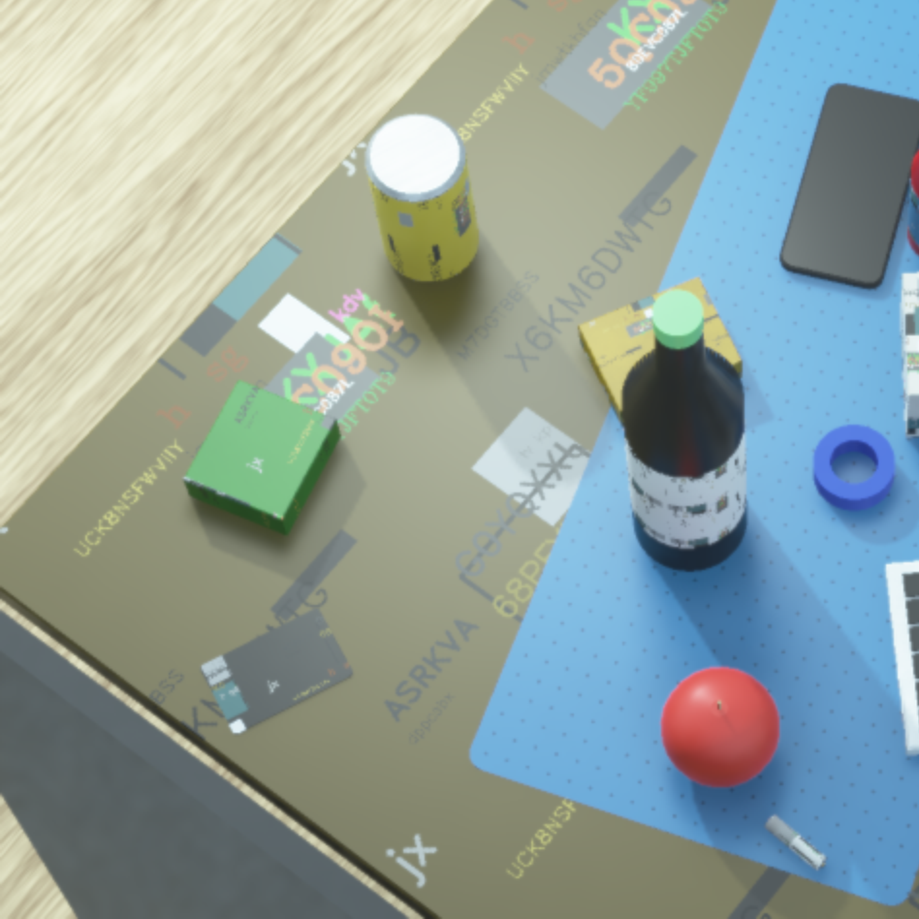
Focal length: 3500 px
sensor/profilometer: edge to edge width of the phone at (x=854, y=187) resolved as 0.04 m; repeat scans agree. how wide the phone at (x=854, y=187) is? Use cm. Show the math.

Actual span ≈ 4.0 cm (given)
No estimate is needed, so the answer is 4.0 cm.
